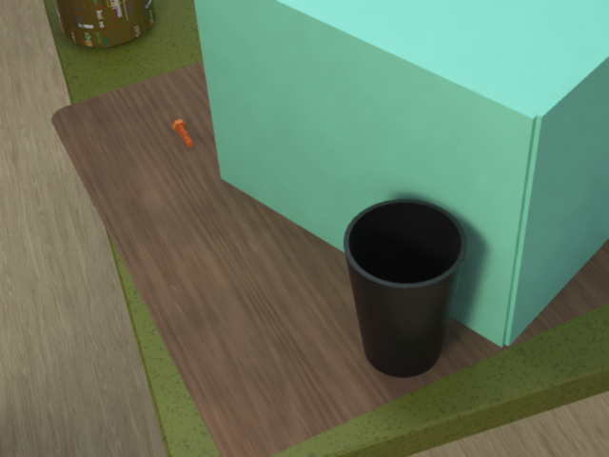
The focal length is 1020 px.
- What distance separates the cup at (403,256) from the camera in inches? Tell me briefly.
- 25.5 inches from the camera.
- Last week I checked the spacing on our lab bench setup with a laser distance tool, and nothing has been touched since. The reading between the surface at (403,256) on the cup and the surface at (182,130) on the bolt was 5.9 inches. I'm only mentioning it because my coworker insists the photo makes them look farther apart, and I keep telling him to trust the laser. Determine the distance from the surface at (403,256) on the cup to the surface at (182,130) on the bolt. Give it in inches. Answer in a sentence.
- I get 5.9 inches.
